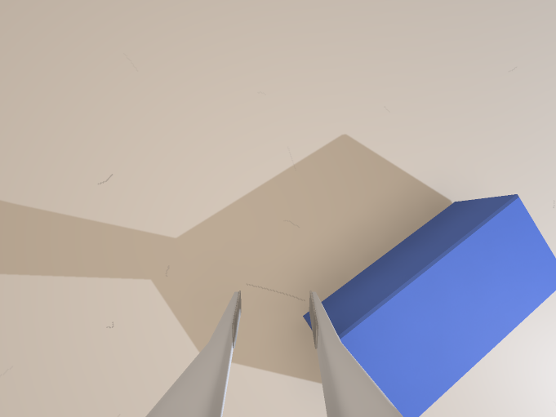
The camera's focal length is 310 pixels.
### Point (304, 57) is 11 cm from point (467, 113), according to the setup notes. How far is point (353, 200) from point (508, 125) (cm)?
Taking depth into account, point (353, 200) and point (508, 125) are 12.1 centimeters apart.

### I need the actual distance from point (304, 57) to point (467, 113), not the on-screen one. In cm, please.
Between point (304, 57) and point (467, 113), the distance is 11 centimeters.

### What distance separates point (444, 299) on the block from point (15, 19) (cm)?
Measured in 3D, the distance from point (444, 299) on the block to point (15, 19) is 24 centimeters.

